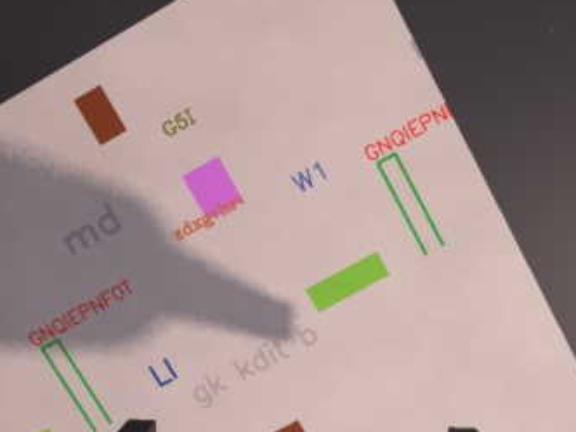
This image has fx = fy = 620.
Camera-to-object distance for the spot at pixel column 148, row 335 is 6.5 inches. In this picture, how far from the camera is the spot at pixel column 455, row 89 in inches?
6.1 inches from the camera.

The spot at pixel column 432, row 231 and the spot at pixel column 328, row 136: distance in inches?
It comes to 1.4 inches.

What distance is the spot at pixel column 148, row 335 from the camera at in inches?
The answer is 6.5 inches.

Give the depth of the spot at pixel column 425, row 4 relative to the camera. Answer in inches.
The depth is 6 inches.

